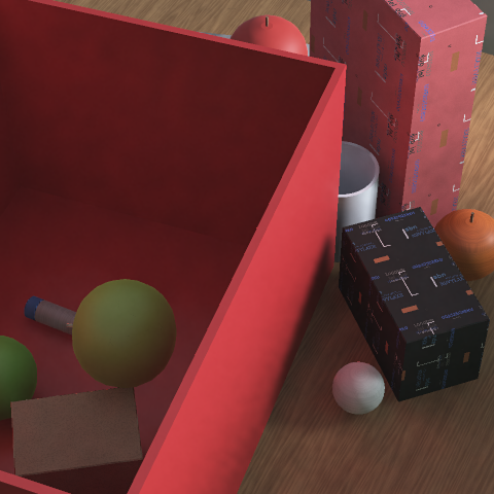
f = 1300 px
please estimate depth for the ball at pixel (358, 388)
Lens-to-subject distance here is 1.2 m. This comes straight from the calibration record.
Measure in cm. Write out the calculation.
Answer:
Depth ≈ 120.0 cm (given)
Answer: 120.0 cm
